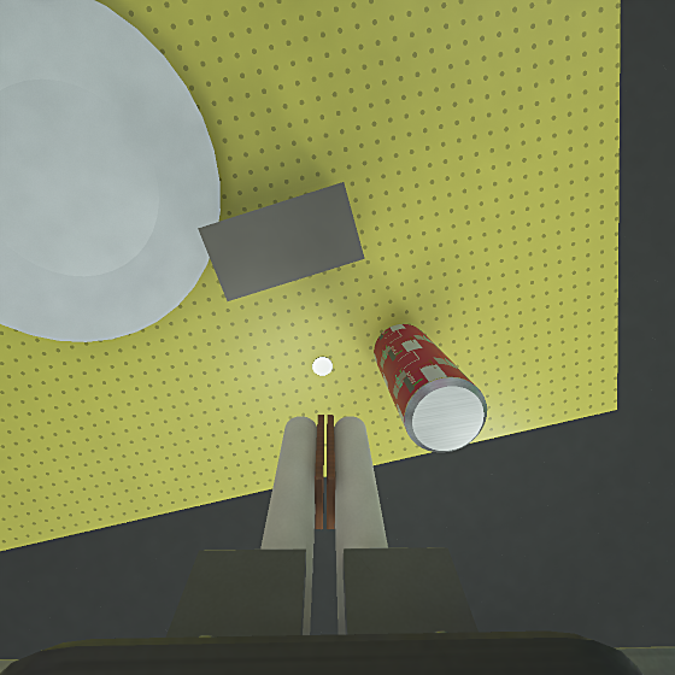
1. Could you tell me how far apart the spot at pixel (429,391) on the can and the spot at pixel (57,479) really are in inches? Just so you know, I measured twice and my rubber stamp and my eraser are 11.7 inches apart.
15.4
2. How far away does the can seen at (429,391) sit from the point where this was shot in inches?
8.8
